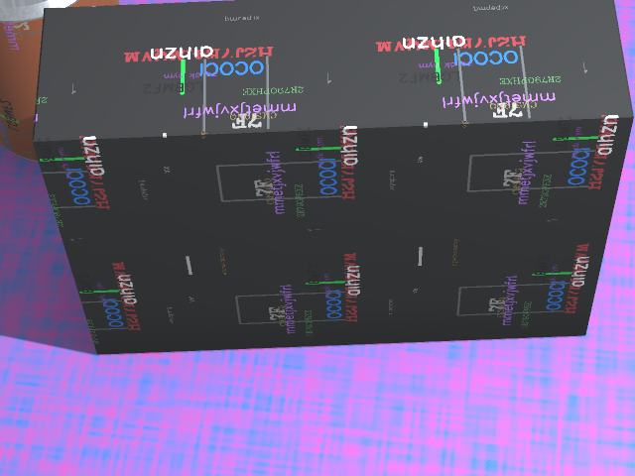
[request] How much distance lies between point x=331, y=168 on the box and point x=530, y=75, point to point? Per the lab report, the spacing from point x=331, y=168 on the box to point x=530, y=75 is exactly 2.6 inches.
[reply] 2.6 inches
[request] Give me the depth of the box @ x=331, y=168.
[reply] Around 19.2 inches
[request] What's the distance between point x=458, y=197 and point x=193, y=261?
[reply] Around 3.6 inches
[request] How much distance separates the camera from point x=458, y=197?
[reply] Around 19.8 inches
